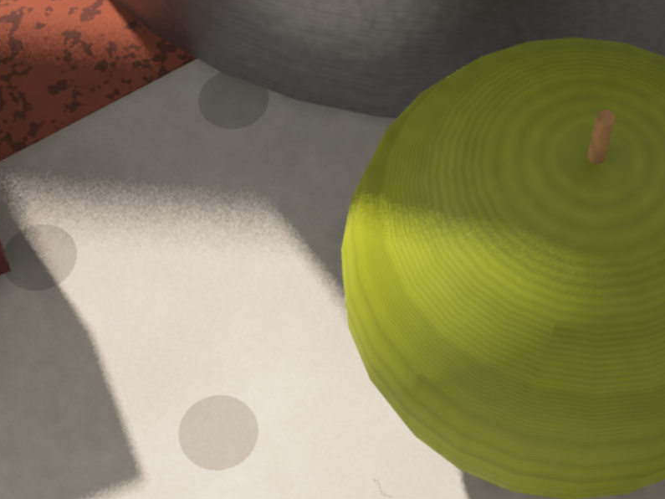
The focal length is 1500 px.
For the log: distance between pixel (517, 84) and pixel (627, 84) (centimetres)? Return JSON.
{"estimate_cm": 1.6}
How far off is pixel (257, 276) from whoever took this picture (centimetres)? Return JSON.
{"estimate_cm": 27.9}
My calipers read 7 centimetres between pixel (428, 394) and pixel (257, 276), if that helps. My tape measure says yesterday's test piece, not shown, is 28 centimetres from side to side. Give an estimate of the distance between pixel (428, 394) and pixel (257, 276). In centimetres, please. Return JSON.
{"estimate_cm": 7}
